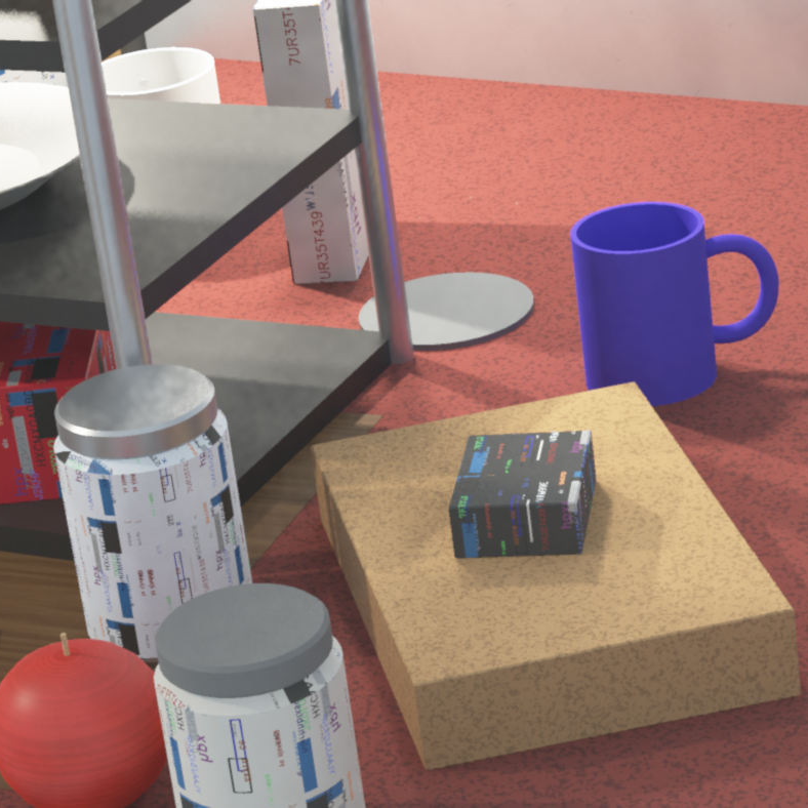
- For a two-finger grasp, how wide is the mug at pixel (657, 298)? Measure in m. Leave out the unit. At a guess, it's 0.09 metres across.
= 0.11
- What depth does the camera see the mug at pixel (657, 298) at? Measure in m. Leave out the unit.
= 1.64
